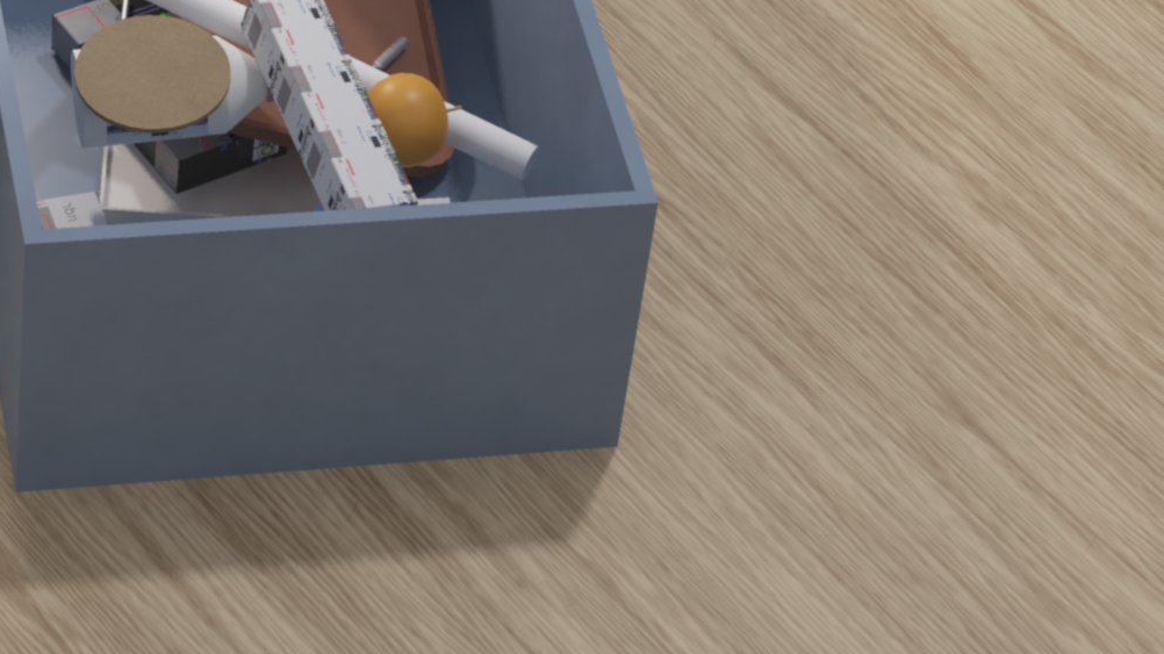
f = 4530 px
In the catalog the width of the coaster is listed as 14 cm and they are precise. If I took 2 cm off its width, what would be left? 12 cm
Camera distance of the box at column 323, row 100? 405 cm
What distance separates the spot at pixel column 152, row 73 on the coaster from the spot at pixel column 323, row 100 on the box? 16 cm
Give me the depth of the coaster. 408 cm
